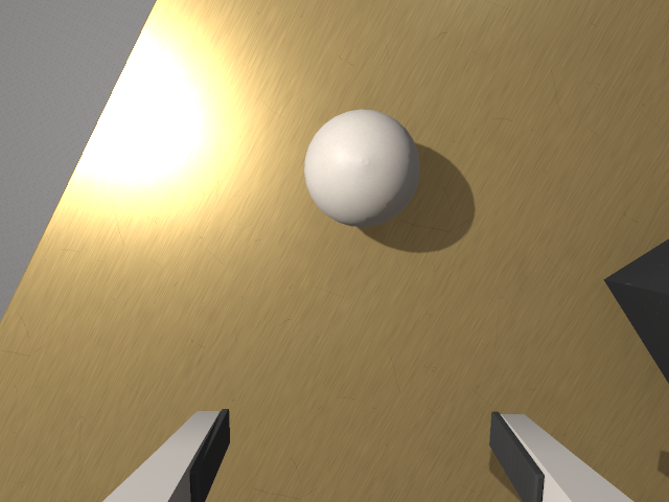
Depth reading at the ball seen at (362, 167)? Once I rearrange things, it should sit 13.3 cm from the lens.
17.4 cm

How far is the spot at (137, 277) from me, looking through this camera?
23.7 cm

